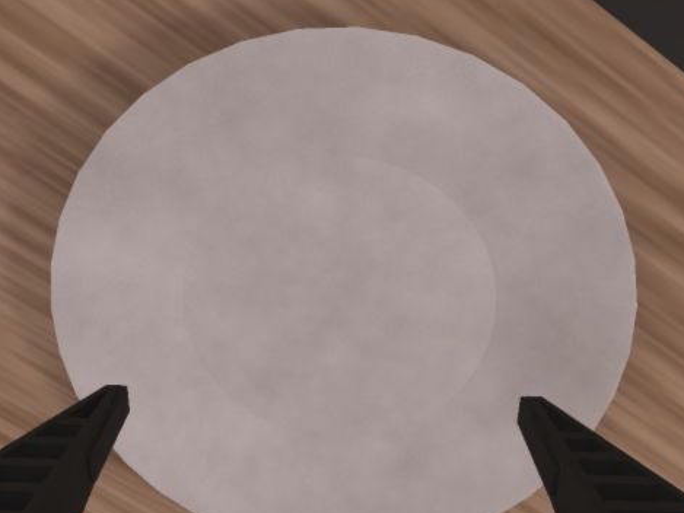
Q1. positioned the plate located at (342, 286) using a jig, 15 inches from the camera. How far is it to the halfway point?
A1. 7.5 inches

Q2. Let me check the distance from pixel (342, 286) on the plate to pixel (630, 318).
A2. 6.1 inches

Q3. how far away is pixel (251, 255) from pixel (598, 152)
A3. 7.7 inches

